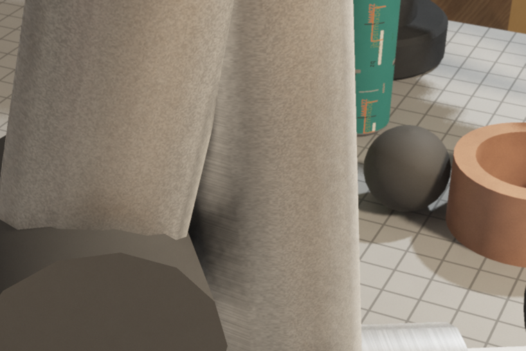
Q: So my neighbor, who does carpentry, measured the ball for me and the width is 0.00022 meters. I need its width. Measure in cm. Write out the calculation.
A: 0.00022 meters can't be right, so I'll go by the picture.
Distance from the camera ~ 76.9 cm
Endpoints: (364, 175), (449, 161)
Apparent span = sqrt((449 - 364)**2 + (175 - 161)**2) = 86 px
Focal length ~ 1190 px
Actual span = distance from the camera * apparent span / focal length = 76.9 * 86 / 1190 = 5.6 cm
